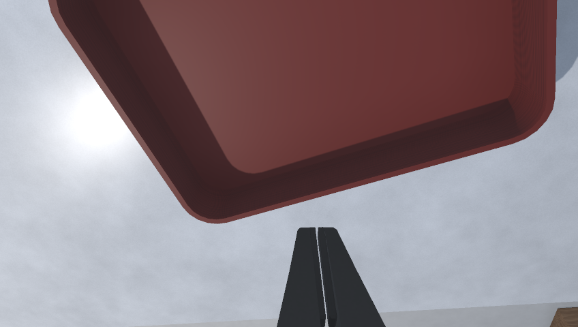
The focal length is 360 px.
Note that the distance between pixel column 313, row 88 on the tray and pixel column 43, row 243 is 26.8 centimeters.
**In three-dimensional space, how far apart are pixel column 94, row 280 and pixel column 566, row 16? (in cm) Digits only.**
40.7

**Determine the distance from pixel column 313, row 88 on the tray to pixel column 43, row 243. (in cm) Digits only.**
26.8

